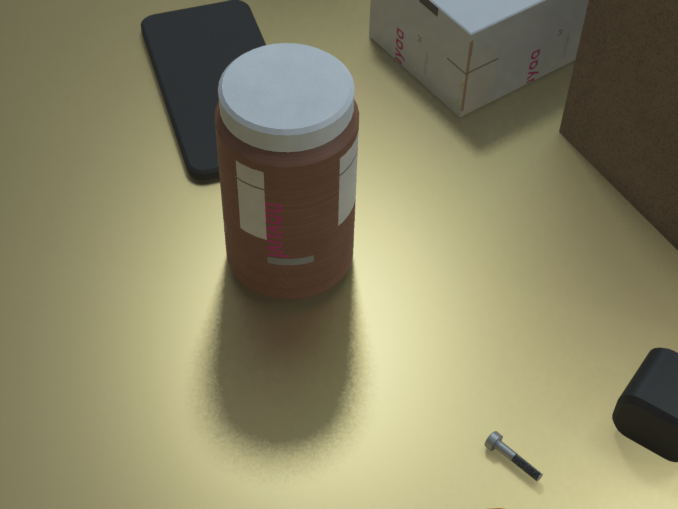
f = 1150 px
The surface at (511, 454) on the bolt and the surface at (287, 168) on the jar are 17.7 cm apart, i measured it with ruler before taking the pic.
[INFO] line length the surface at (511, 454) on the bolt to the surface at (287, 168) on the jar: 17.7 cm.
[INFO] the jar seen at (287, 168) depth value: 54.4 cm.
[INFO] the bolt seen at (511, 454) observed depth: 56.1 cm.
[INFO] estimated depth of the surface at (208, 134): 69.9 cm.
